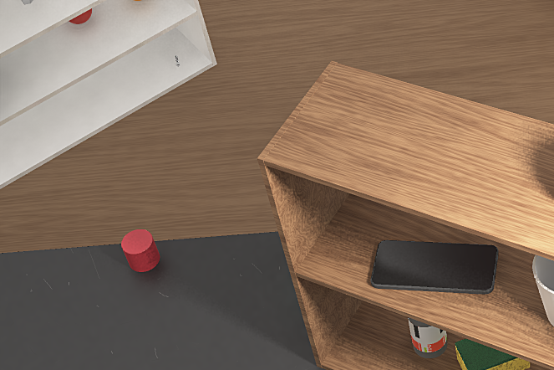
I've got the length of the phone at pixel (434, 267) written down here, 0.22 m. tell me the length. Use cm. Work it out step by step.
Real size: about 22.0 cm (given)
No estimate is needed, so the answer is 22.0 cm.
